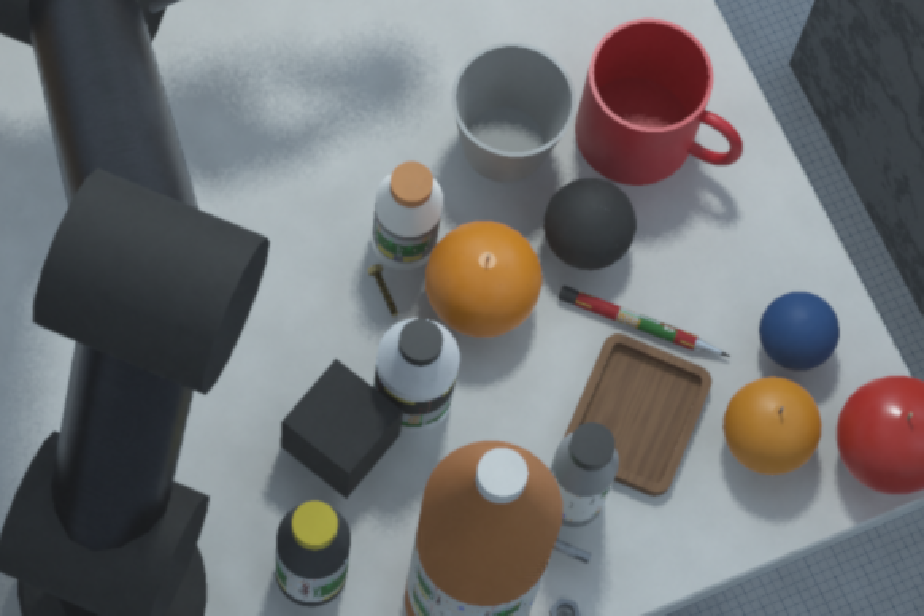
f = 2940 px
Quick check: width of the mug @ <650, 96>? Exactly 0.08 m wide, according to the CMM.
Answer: 0.08 m.
